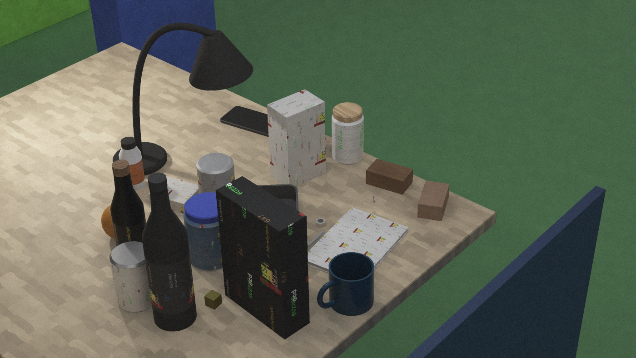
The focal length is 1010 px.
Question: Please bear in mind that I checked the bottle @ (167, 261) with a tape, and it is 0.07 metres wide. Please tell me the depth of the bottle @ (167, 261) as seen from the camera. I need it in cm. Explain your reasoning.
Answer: Real span ≈ 7.0 cm (as stated)
Edge pixels: (144, 254), (189, 249)
Span in pixels = √((189 - 144)² + (254 - 249)²) = 45 px
Depth = focal length × real span / span in pixels = 1010 × 7.0 / 45 = 157.1 cm
